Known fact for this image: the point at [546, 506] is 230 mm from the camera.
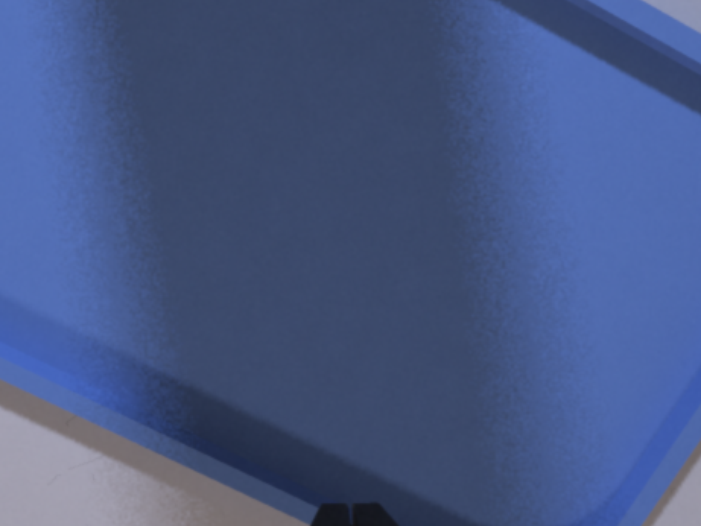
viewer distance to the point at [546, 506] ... 230 mm.
